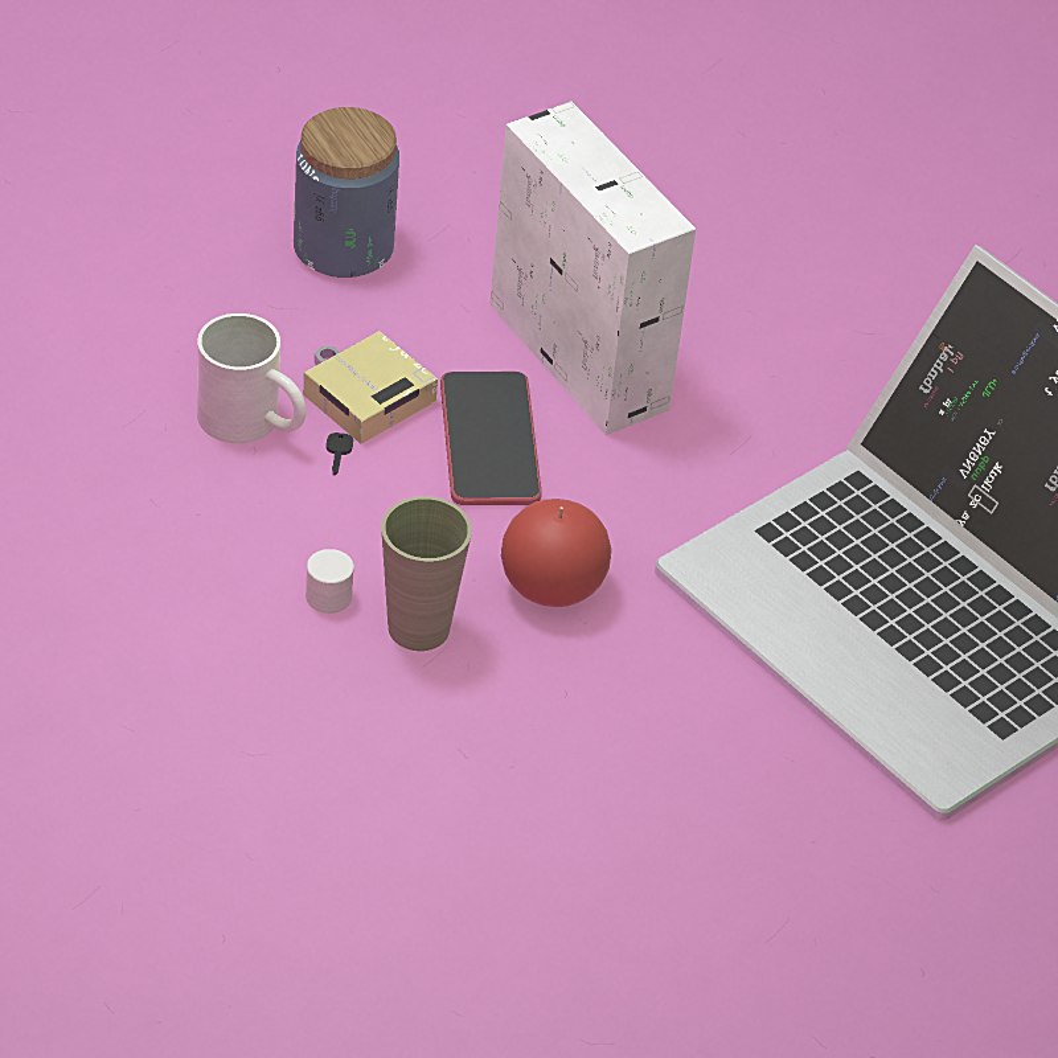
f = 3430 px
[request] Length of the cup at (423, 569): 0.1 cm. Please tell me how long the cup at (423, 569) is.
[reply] 0.1 cm can't be right. It looks like about 0.1 m.
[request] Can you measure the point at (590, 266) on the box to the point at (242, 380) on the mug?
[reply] 0.3 m.
